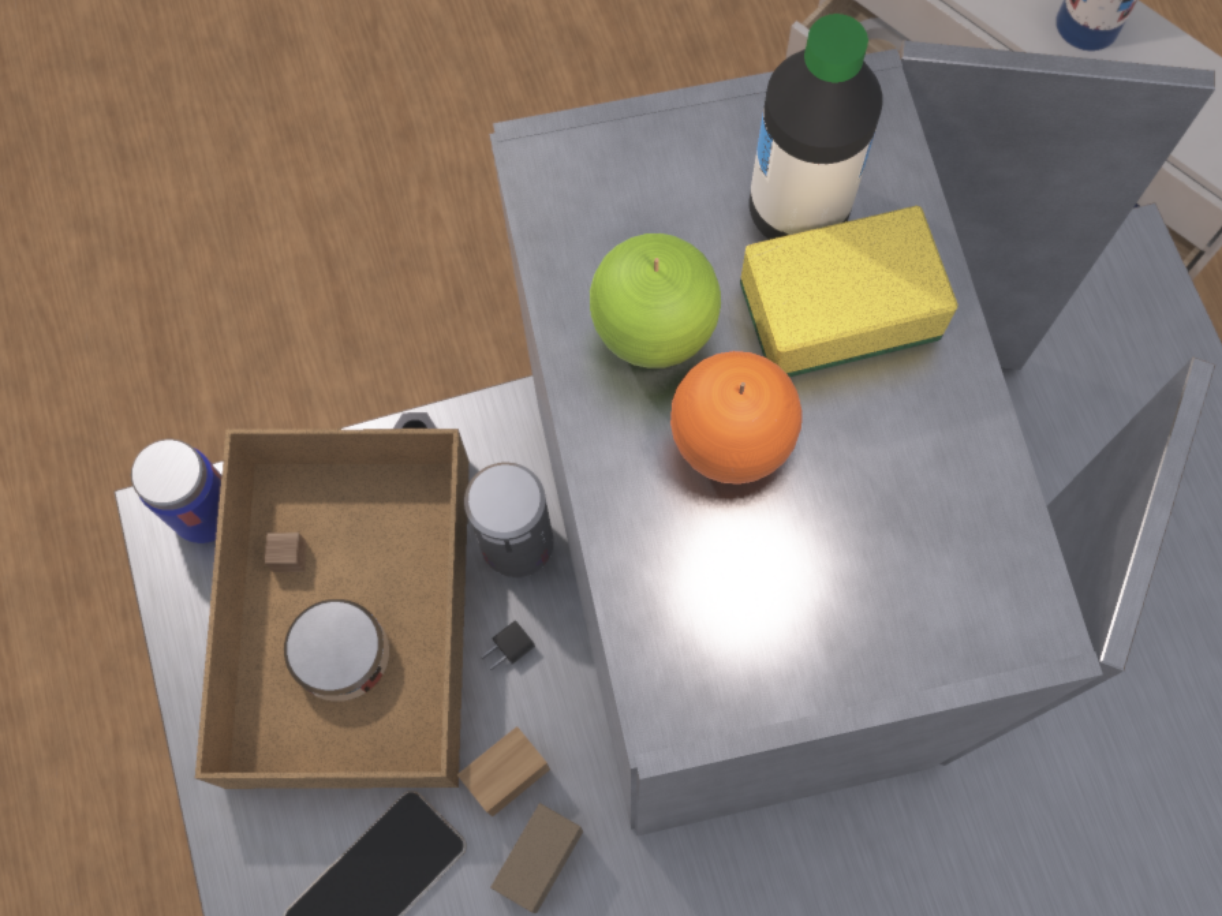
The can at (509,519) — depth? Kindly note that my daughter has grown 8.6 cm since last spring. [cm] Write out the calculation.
Actual span ≈ 6.2 cm
Edge pixels: (474, 532), (546, 508)
Span in the image = sqrt((546 - 474)^2 + (532 - 508)^2) = 76 px
Focal length ≈ 1230 px
Distance from the camera = focal length * actual span / span in the image = 1230 * 6.2 / 76 = 100.3 cm
